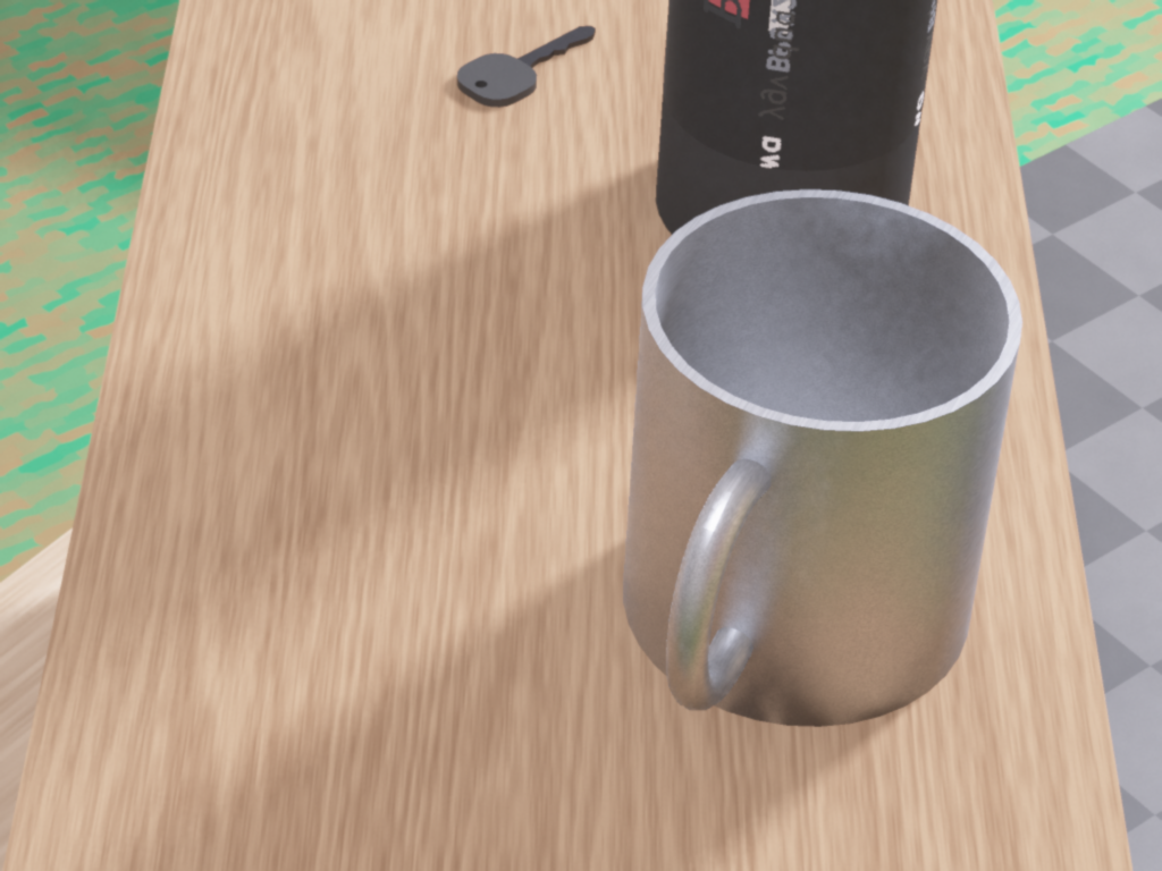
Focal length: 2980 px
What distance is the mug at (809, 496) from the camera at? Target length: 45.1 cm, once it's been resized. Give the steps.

Real size ≈ 13.2 cm
Edges: (768, 721), (850, 193)
Apparent size = sqrt((850 - 768)^2 + (721 - 193)^2) = 534 px
Distance = focal length * real size / apparent size = 2980 * 13.2 / 534 = 73.7 cm
